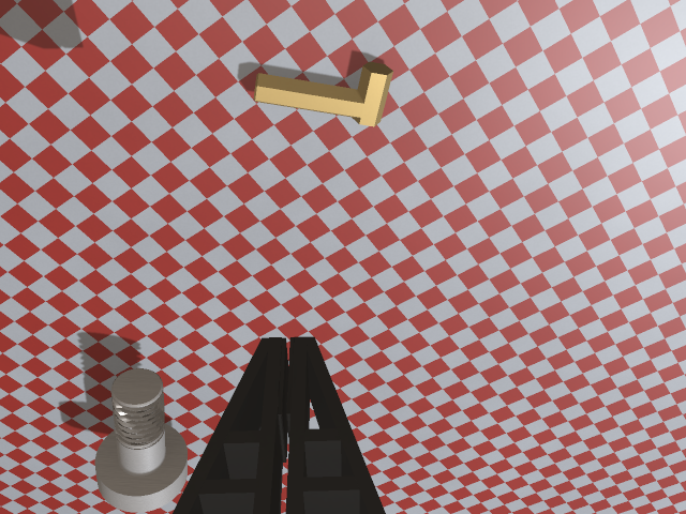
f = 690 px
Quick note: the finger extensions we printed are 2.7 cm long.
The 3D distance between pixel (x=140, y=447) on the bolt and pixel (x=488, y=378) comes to 14.7 cm.
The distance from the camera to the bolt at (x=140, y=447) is 27.3 cm.
